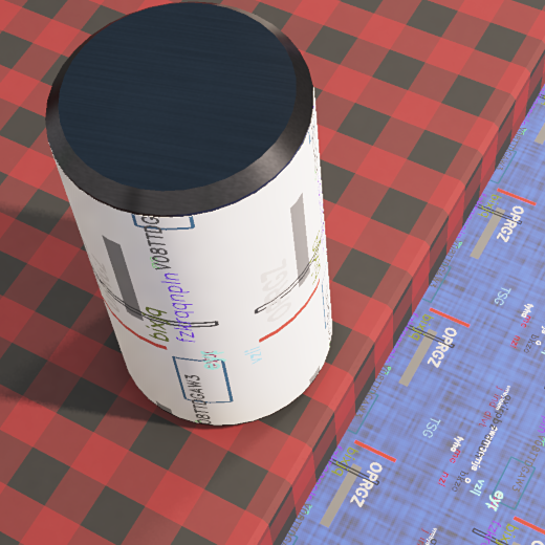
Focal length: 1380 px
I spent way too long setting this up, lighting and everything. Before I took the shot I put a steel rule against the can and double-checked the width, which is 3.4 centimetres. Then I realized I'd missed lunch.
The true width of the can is 3.4 centimetres.
